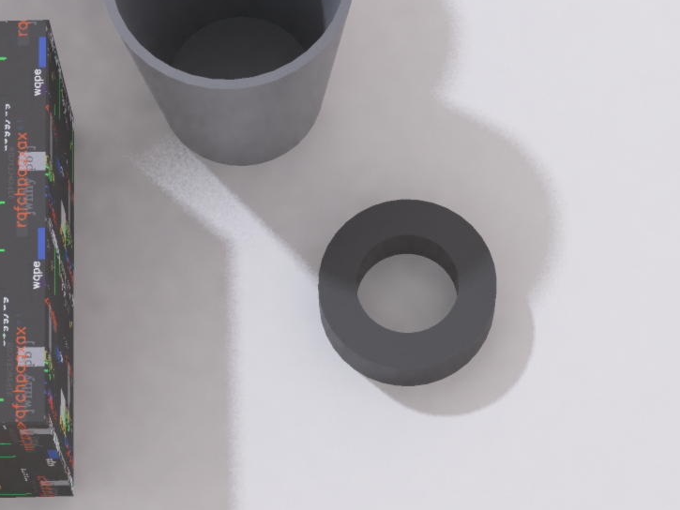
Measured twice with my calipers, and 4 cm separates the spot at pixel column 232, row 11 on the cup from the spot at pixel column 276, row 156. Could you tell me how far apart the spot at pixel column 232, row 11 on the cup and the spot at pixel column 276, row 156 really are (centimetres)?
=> 4 cm
